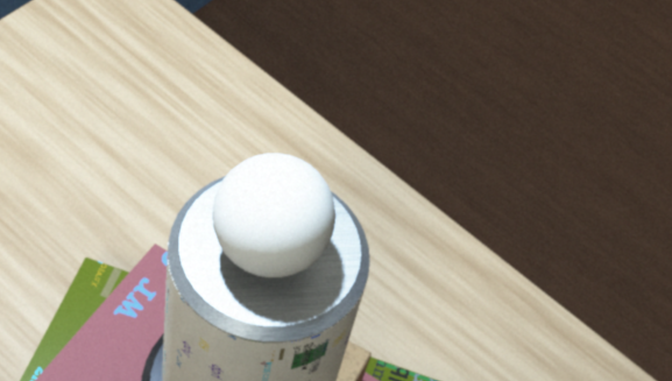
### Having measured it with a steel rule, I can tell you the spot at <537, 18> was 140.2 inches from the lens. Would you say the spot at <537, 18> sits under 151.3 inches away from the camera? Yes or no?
Yes

